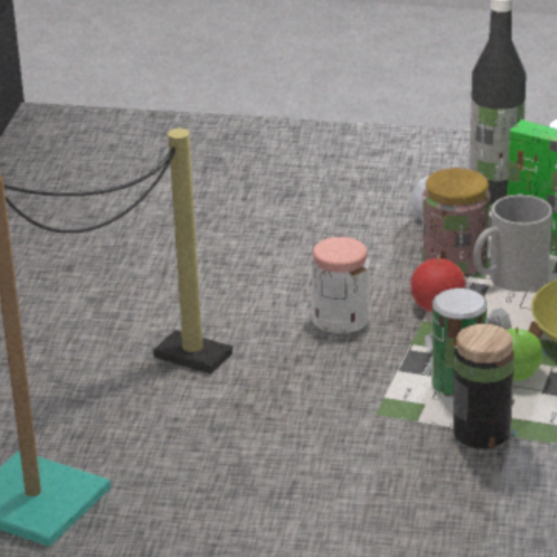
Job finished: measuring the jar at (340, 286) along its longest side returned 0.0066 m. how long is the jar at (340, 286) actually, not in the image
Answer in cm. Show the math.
0.0066 m can't be right, so I'll go by the picture.
Distance from the camera ≈ 259.5 cm
Edge pixels: (340, 238), (340, 334)
Apparent size = 334 − 238 = 96 px
Focal length ≈ 2040 px
Real size = distance from the camera × apparent size / focal length = 259.5 × 96 / 2040 = 12.2 cm
